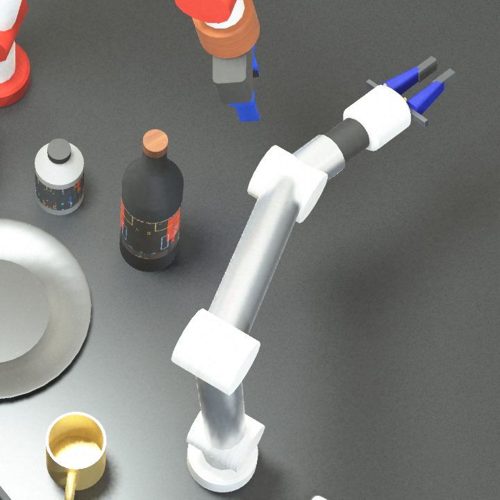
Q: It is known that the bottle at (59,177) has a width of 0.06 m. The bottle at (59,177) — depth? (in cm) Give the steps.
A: Physical size ~ 6.0 cm (your figure)
Edge pixels: (35, 176), (83, 176)
Apparent size = 83 - 35 = 48 px
Focal length ~ 2650 px
Depth = focal length * physical size / apparent size = 2650 * 6.0 / 48 = 331.2 cm
